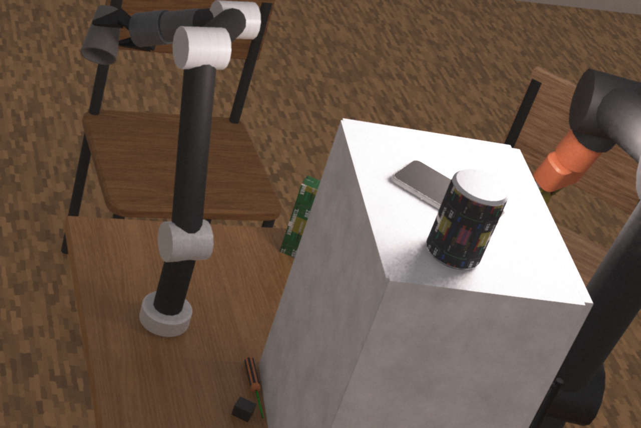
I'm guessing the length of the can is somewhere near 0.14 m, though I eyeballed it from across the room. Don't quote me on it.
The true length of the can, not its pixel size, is 0.13 m.
